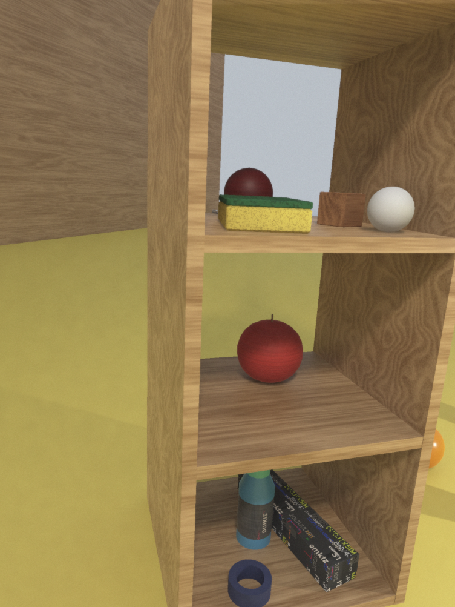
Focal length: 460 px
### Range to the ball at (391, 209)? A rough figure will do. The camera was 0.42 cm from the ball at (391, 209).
About 0.42 m, going by the photo. Is 0.42 cm a typo?

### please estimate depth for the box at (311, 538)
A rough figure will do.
0.55 m

